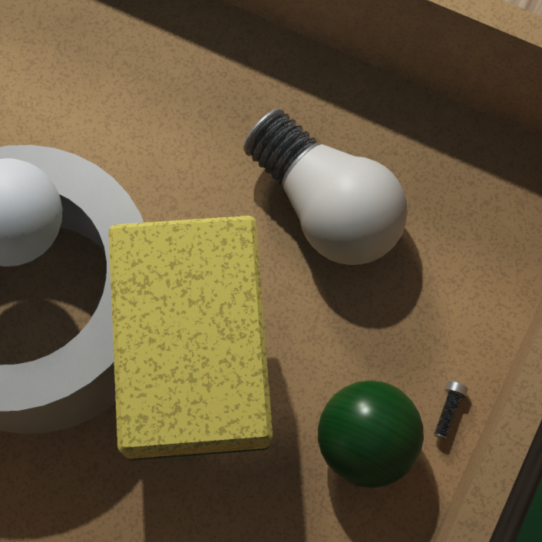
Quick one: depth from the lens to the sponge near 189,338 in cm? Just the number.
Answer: 42.4
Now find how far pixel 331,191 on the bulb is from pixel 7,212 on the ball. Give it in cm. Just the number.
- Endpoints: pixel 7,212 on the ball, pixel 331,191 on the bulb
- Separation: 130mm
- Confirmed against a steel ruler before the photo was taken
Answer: 13
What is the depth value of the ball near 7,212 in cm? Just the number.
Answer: 43.5
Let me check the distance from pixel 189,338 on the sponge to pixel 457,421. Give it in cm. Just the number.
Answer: 13.2
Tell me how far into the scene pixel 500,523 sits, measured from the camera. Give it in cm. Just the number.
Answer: 47.4
